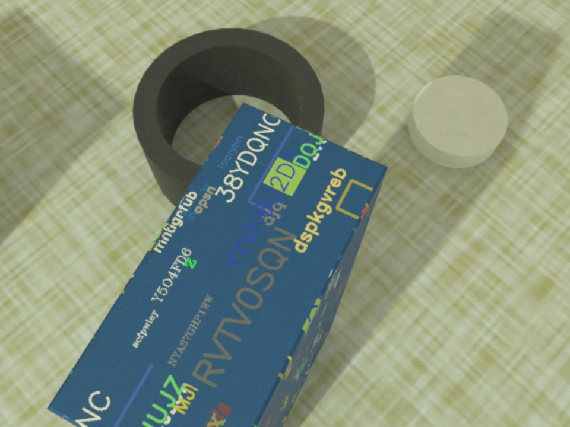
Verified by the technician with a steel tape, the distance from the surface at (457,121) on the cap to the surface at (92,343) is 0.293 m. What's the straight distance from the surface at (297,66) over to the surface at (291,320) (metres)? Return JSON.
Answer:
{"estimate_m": 0.234}
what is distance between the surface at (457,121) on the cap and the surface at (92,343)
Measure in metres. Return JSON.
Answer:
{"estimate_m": 0.293}
